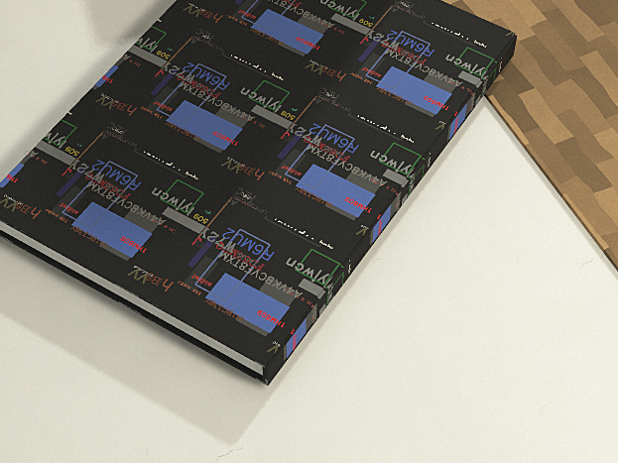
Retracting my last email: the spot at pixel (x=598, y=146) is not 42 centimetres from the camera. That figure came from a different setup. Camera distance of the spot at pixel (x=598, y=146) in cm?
54 centimetres

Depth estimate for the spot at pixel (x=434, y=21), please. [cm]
56.1 centimetres

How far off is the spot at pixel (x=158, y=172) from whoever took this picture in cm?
51.5 centimetres

